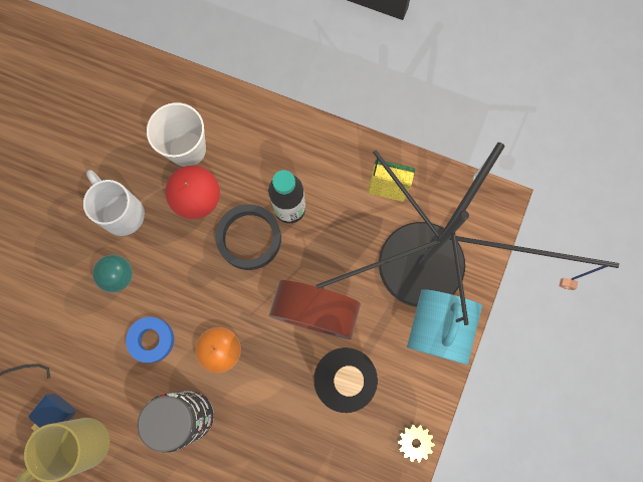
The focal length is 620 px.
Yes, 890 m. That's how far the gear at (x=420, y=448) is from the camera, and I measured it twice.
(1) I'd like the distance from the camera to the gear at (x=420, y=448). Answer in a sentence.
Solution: About 886 millimetres, going by the photo. Is 890 m a typo?
